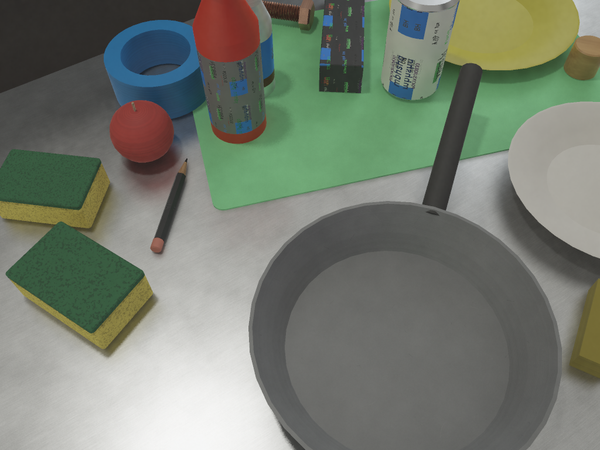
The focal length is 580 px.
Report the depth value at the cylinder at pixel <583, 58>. 641 millimeters
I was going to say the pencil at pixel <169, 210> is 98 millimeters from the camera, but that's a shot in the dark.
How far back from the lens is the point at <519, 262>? 478 millimeters
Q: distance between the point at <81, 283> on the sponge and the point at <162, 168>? 166 millimeters
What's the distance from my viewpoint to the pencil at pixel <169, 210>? 555 millimeters
